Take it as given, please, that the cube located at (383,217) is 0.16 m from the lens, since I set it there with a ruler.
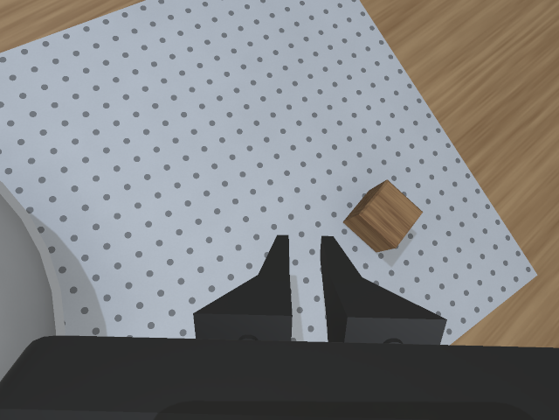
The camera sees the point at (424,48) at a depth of 0.208 m.
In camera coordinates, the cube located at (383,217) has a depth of 0.16 m.
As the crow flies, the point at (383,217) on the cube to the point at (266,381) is 0.108 m.
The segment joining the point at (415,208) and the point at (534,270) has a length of 0.08 m.
